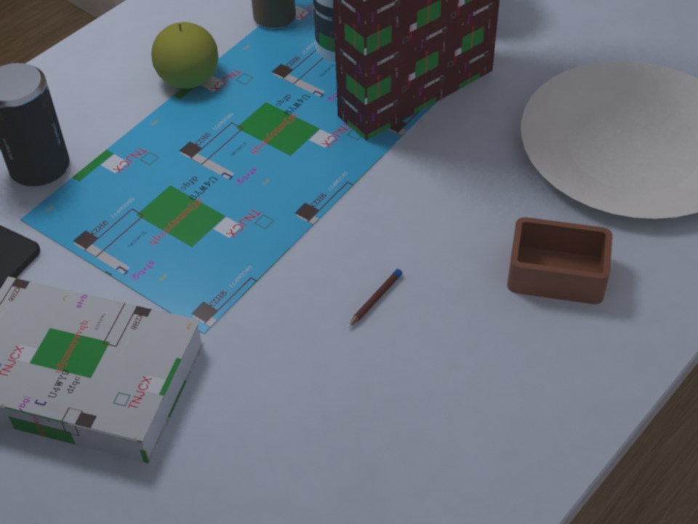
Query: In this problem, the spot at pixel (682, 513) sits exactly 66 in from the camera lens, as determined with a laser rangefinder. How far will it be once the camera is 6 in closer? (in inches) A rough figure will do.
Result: 60 in
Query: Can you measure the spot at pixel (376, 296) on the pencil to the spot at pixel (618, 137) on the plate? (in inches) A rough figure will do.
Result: 14 in
